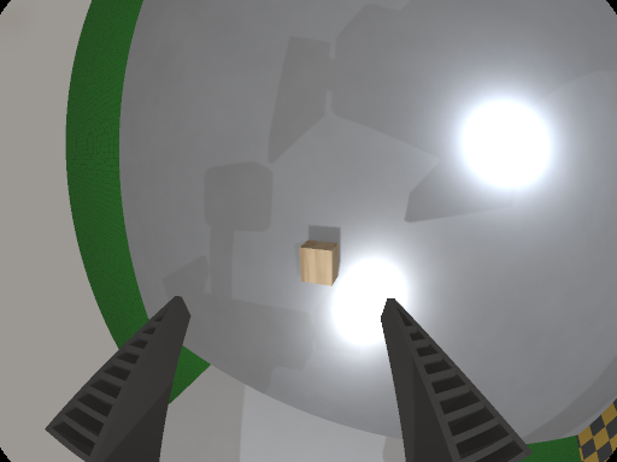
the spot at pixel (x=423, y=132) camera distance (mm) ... 113
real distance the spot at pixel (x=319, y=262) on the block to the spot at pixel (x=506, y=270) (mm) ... 125
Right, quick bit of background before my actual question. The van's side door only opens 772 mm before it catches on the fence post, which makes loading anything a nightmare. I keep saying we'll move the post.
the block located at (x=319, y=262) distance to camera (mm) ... 146
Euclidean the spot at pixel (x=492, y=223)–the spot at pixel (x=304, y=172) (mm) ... 123
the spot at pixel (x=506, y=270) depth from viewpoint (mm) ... 112
